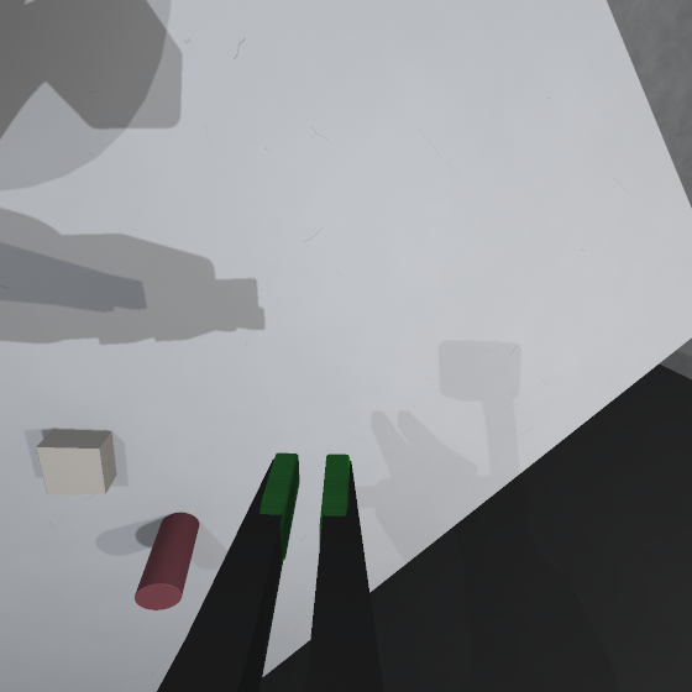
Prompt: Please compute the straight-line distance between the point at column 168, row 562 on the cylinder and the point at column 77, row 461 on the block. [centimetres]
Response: Approximately 8.8cm.

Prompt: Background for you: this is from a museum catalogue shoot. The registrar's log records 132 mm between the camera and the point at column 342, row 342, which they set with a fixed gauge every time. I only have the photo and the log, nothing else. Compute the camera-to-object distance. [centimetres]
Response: That's 13.2cm.

